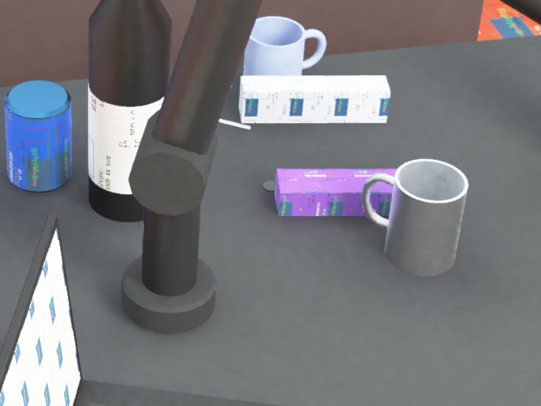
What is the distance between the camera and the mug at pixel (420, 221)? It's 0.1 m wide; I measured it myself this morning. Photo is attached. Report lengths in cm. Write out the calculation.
Real size ≈ 10.0 cm, as given
Endpoints: (363, 206), (461, 224)
Apparent size = √((461 − 363)² + (224 − 206)²) = 100 px
Focal length ≈ 1480 px
Distance = focal length × real size ÷ apparent size = 1480 × 10.0 ÷ 100 = 148.0 cm
